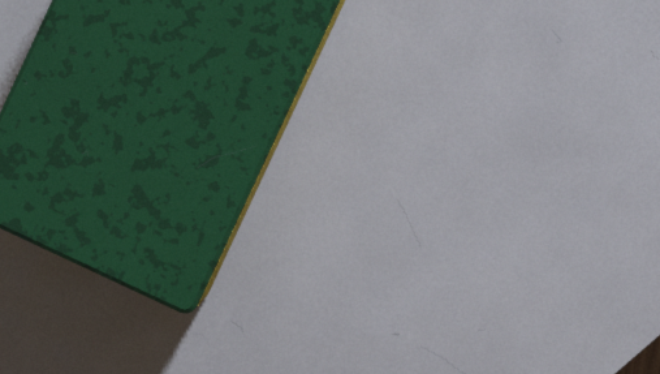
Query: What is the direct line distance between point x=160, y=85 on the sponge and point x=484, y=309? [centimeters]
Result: Somewhere around 9.7 cm.
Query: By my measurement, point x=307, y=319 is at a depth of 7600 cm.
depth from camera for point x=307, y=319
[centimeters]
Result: It looks closer to 56.5 cm, so I'd double-check that 7600 cm.
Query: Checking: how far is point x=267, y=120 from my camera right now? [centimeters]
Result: The depth is 52.4 cm.
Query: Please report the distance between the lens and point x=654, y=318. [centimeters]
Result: Its depth is about 56.3 cm.
